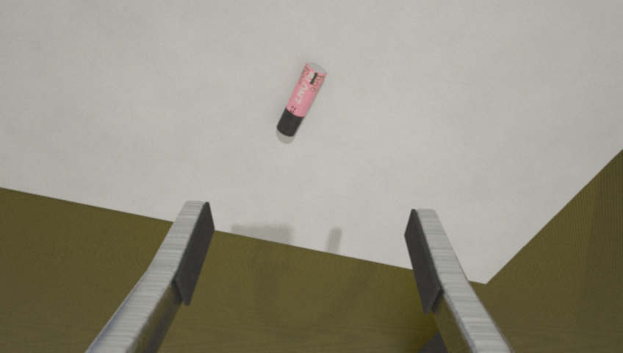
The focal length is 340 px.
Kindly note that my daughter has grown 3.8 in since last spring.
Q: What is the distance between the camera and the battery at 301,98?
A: Around 8.4 in.
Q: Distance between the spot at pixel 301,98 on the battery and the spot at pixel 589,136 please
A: Around 8.3 in.
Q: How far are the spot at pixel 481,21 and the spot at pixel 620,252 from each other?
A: Around 86.3 in.
